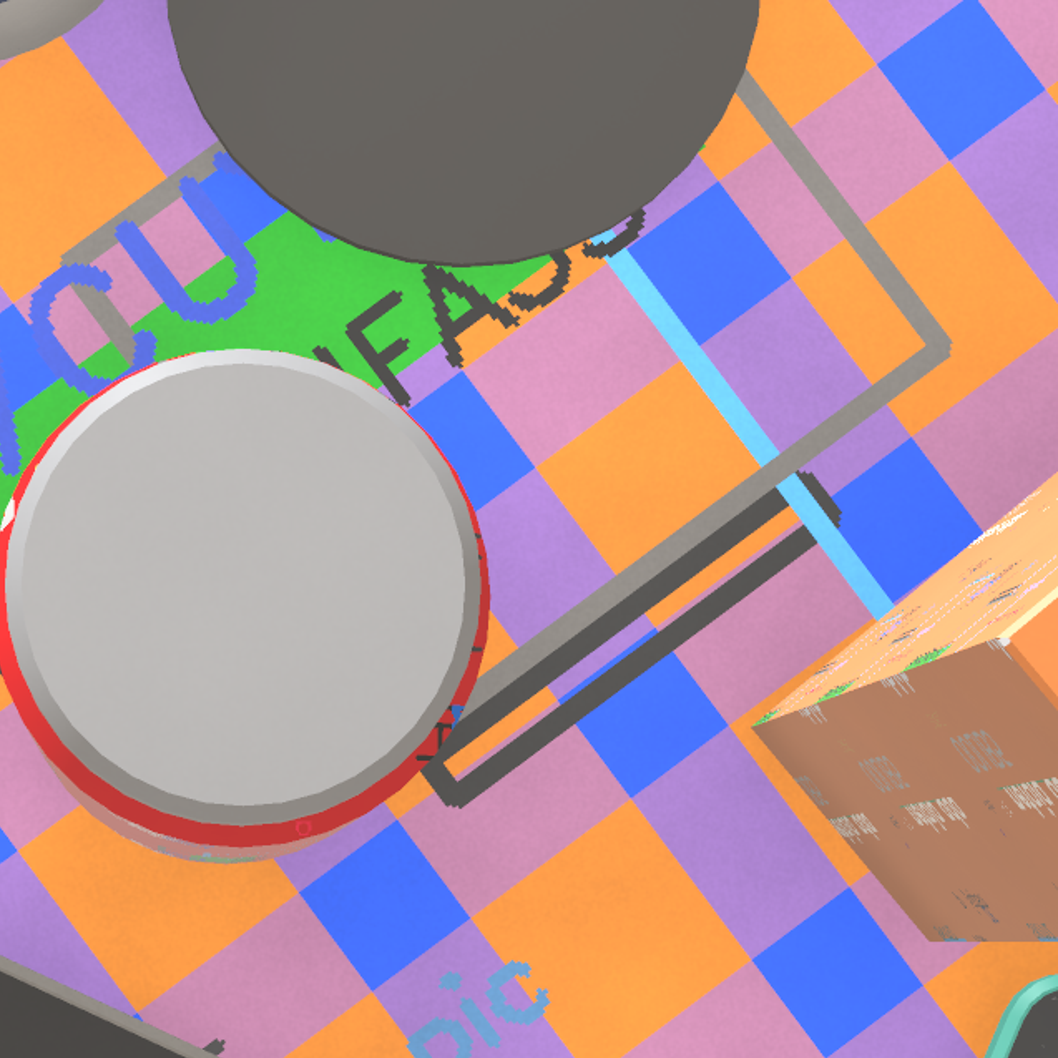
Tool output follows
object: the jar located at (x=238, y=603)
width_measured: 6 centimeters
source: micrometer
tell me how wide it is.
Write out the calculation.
Actual size: about 6.0 cm (your figure)
So the width is 6.0 cm.
